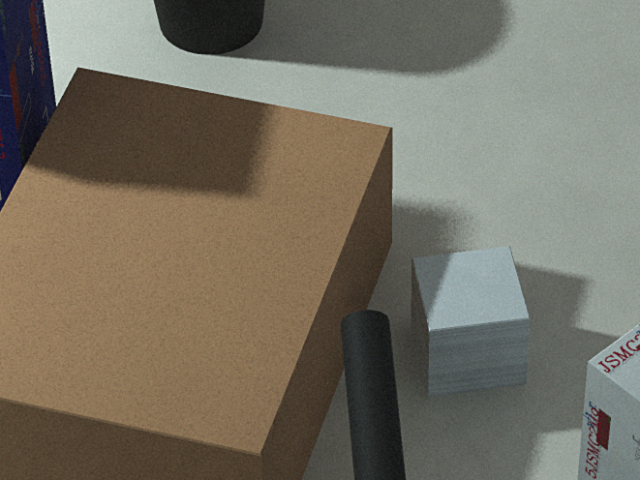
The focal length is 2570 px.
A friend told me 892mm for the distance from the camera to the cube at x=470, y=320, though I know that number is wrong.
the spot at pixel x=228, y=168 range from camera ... 1255mm.
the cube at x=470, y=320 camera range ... 1230mm.
